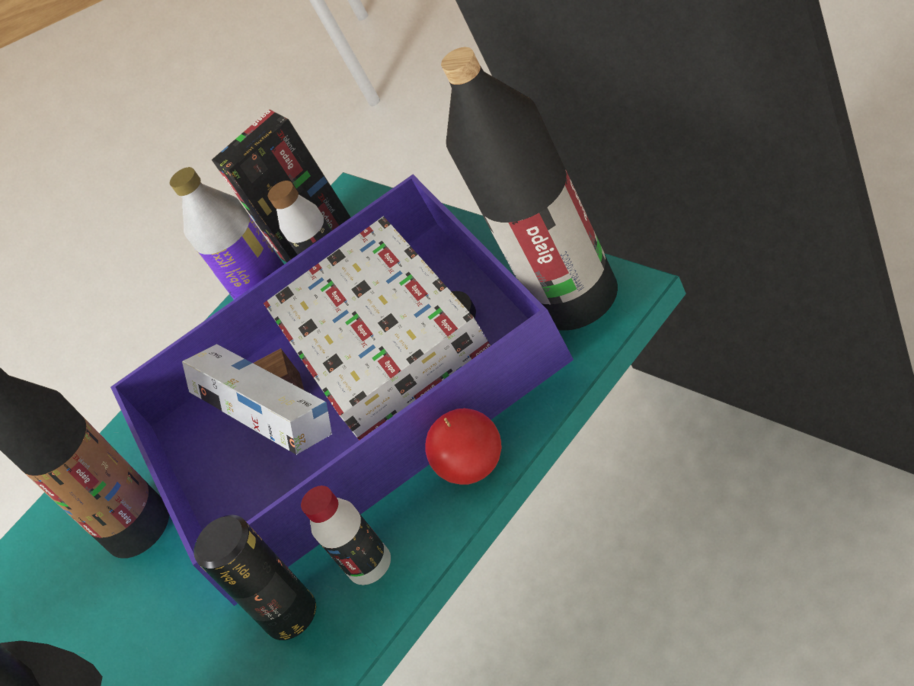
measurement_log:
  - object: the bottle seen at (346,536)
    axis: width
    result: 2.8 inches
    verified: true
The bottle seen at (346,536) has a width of 2.8 inches.
